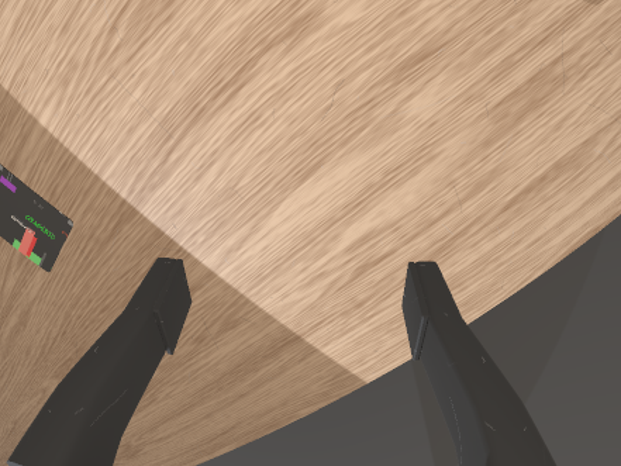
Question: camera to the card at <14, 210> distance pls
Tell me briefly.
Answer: About 22.2 cm.

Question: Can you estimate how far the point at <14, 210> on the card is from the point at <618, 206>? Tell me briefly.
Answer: Roughly 39.4 cm.

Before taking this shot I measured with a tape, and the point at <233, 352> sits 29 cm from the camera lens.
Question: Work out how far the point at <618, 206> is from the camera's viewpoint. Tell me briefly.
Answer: 22.4 cm.

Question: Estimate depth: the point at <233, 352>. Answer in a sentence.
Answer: I'll go with the given 29 cm.

